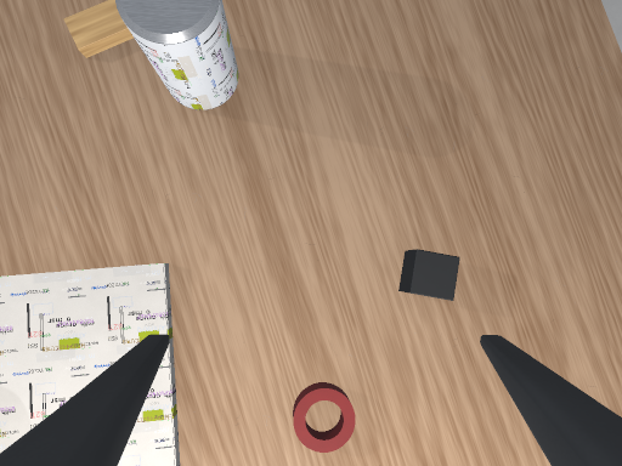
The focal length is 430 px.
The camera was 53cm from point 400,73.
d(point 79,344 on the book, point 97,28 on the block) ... 36cm
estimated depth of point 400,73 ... 53cm
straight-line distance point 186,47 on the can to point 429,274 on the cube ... 33cm
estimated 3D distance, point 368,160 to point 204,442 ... 38cm
